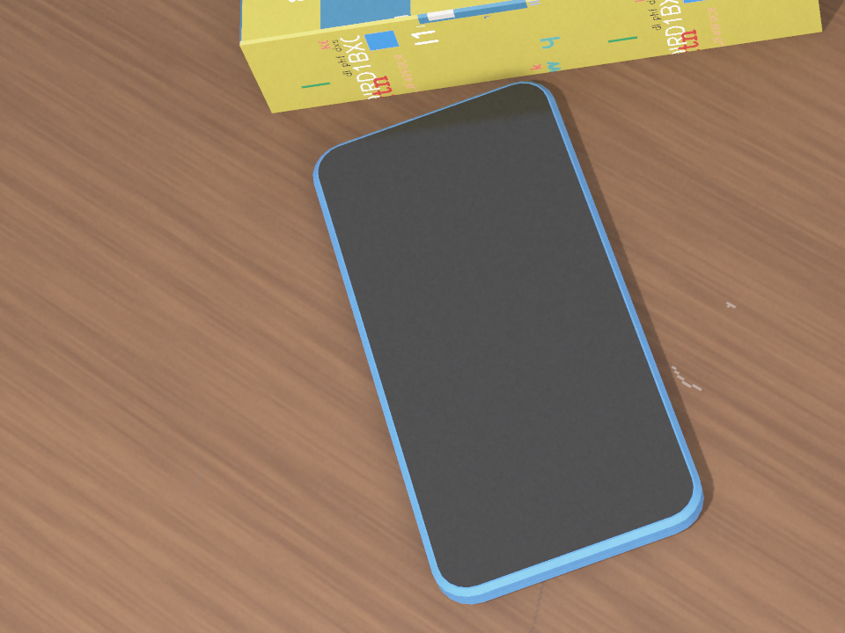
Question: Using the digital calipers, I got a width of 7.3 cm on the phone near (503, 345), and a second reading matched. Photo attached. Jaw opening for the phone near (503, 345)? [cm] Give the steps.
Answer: Physical size = 7.3 cm (from the question)
No estimate is needed, so the answer is 7.3 cm.
